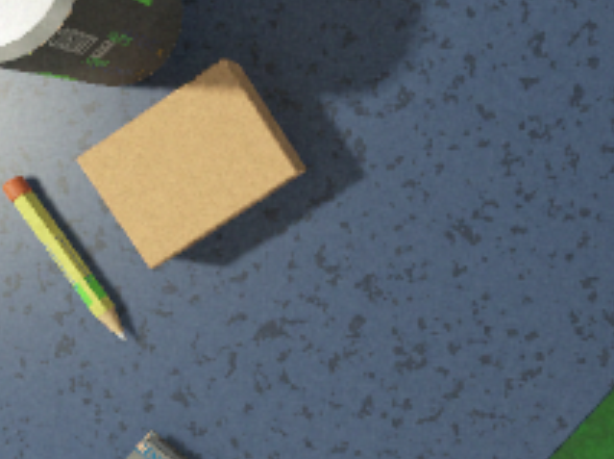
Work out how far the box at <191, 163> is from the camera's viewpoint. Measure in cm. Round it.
36 centimetres.
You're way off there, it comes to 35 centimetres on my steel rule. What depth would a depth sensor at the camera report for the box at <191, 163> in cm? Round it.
35 centimetres.
